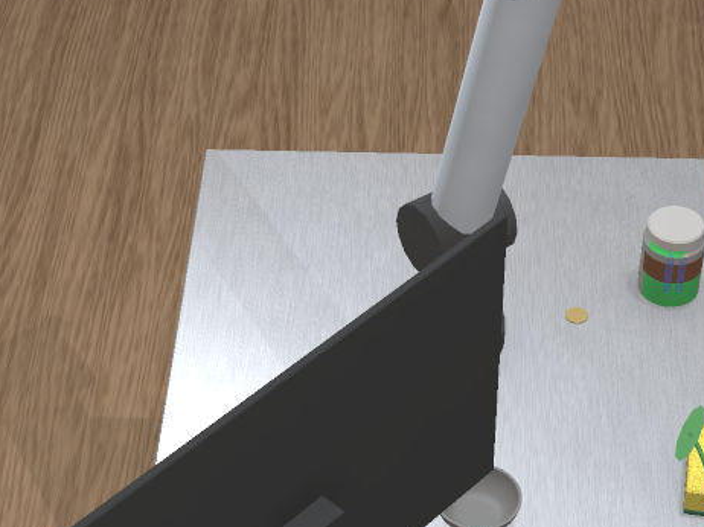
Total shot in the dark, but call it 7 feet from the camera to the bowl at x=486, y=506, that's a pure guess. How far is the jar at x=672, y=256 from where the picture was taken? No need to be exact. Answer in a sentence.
The camera is 7 feet from the jar at x=672, y=256.
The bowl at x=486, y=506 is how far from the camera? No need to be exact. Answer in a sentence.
The bowl at x=486, y=506 sits about 6 feet away.
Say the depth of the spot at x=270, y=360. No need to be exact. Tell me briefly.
7 feet.
